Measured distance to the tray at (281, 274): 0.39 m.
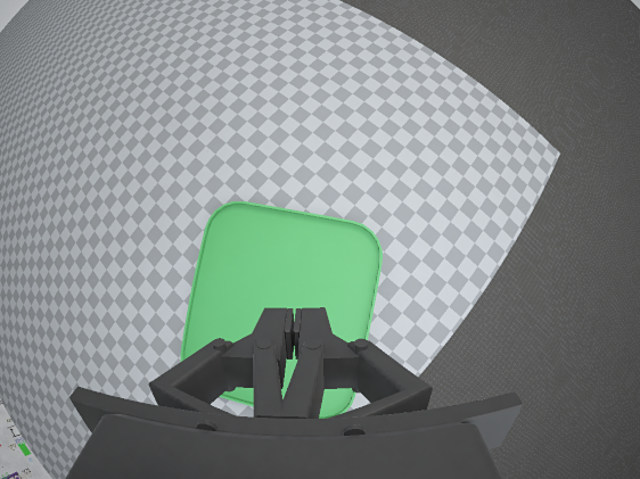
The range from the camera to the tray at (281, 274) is 0.39 m.
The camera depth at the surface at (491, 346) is 1.02 m.
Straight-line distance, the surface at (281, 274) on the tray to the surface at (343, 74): 0.32 m.
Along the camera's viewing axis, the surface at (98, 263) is 0.41 m out.
